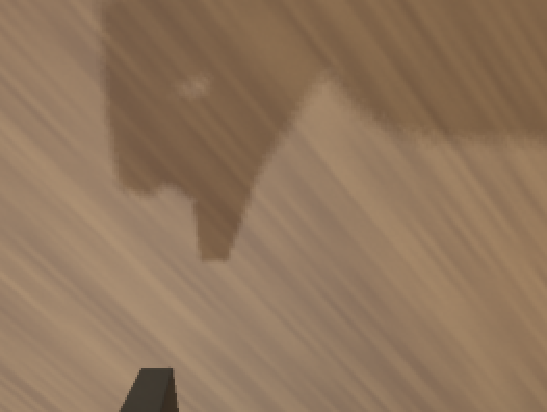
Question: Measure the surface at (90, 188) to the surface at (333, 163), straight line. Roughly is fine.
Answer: Around 4 centimeters, point to point.

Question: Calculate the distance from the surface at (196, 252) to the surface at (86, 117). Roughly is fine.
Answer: 3 centimeters or so.

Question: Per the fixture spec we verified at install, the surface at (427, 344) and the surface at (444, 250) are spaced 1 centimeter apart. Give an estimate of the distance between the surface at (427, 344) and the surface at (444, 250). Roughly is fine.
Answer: It's 1 centimeter.

